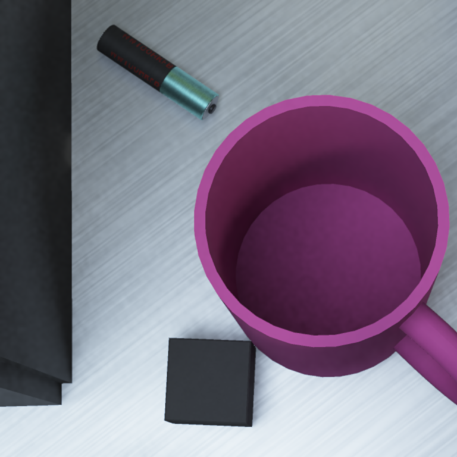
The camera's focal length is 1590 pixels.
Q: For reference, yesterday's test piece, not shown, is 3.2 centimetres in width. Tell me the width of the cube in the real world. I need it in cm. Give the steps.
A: Distance: about 50.3 cm
Opposite edges: (166, 380), (254, 384)
Size in pixels = sqrt((254 - 166)^2 + (384 - 380)^2) = 88 px
True size = distance * size in pixels / focal length = 50.3 * 88 / 1590 = 2.8 cm
